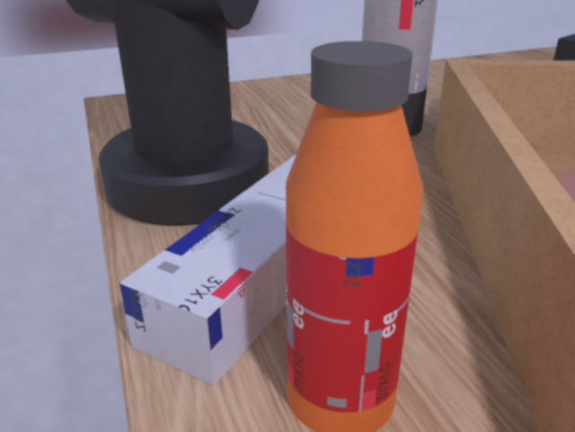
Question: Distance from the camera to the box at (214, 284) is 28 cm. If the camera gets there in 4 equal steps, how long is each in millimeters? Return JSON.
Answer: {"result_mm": 70}

